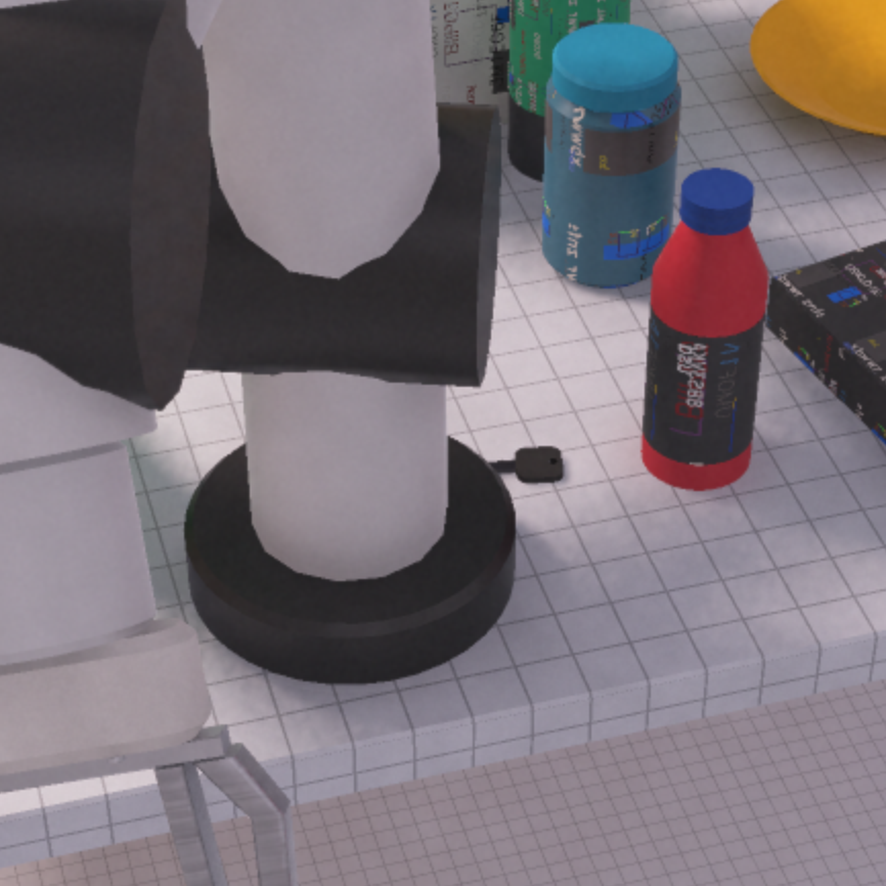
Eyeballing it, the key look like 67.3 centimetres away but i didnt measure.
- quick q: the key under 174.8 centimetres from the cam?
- yep
